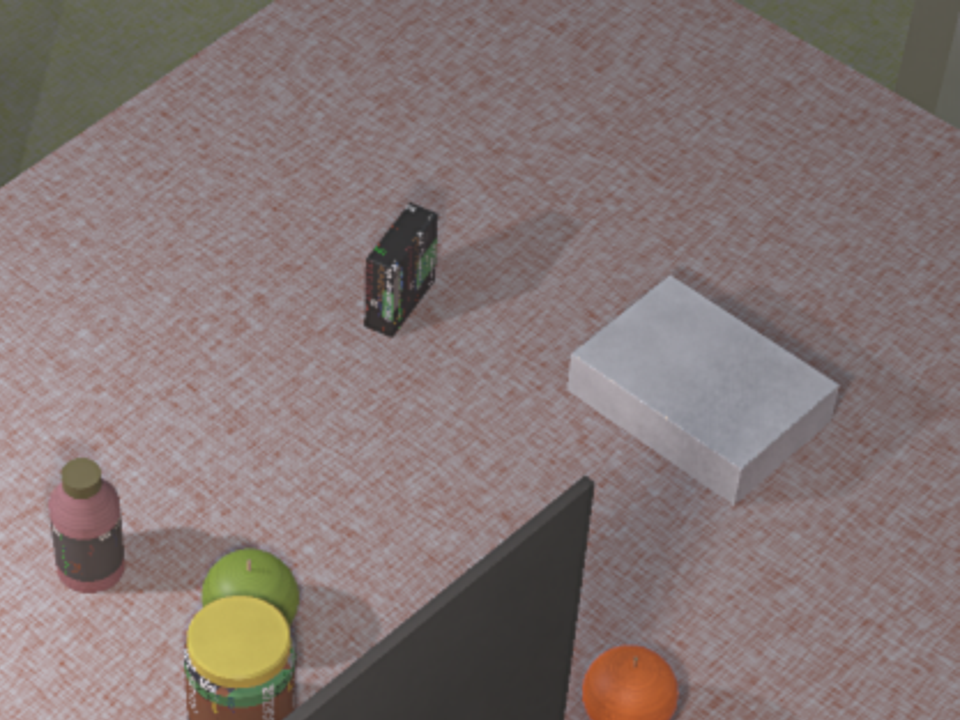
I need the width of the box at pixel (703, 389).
about 0.18 m
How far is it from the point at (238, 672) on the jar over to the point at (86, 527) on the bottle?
about 0.19 m
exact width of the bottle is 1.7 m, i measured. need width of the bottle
It looks closer to 0.05 m, so I'd double-check that 1.7 m.
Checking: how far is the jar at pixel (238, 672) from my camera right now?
about 1.89 m
